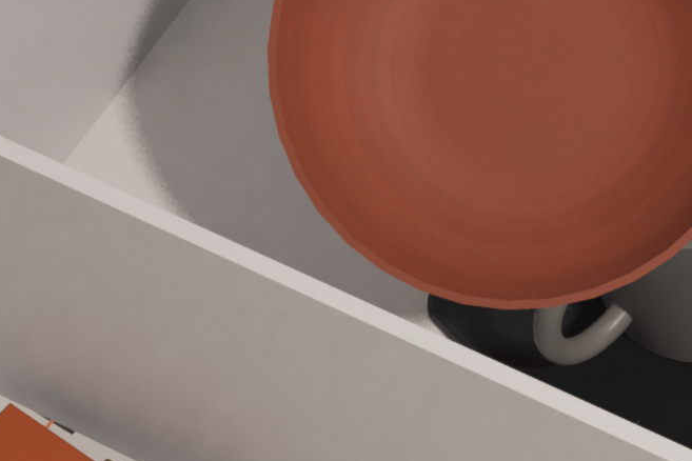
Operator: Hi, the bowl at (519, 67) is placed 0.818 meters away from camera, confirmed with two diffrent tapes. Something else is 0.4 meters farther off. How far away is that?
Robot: 1.218 meters
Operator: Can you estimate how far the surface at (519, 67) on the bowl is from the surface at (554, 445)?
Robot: 0.168 meters
